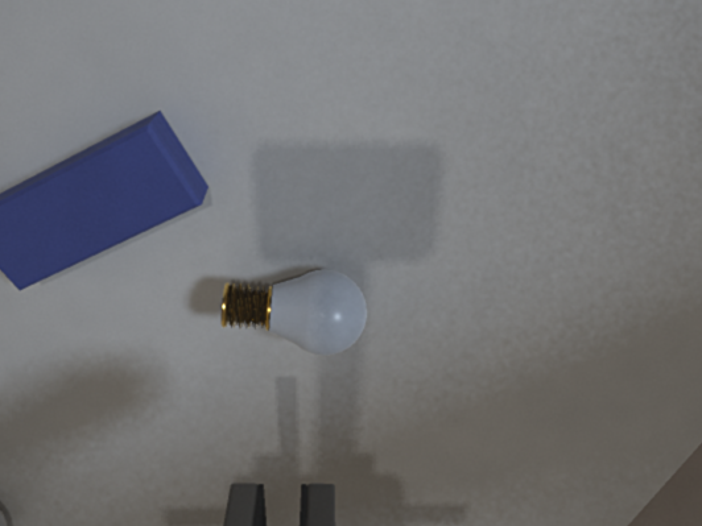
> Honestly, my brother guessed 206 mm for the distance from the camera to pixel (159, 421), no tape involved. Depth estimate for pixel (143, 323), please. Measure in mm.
220
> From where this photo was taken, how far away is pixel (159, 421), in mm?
248
